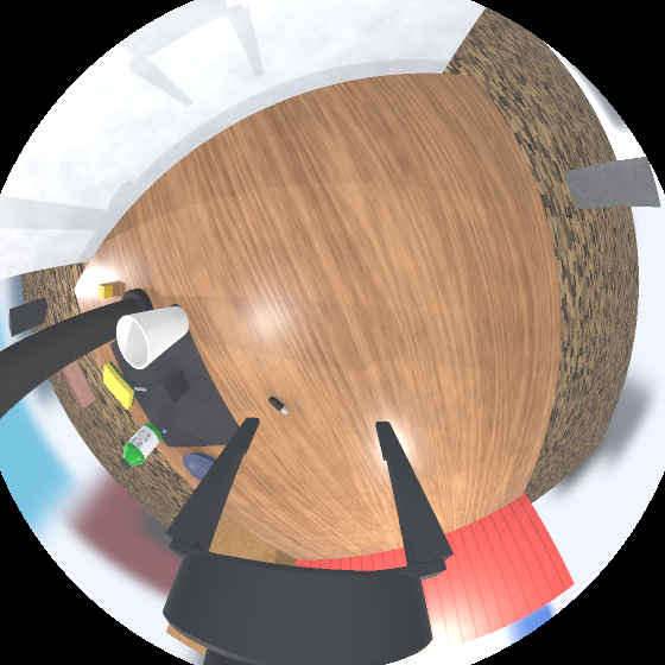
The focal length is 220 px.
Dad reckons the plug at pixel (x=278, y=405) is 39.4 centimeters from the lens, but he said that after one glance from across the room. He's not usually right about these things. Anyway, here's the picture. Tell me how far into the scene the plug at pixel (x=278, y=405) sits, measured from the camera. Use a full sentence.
The z-distance from the camera to the plug at pixel (x=278, y=405) is 35.5 centimeters.
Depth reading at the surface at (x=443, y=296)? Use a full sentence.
The surface at (x=443, y=296) has a depth from the camera of 30.8 centimeters.
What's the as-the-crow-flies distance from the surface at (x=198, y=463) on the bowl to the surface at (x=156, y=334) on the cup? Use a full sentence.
In the real scene, the surface at (x=198, y=463) on the bowl and the surface at (x=156, y=334) on the cup are separated by 39.8 centimeters, point to point.
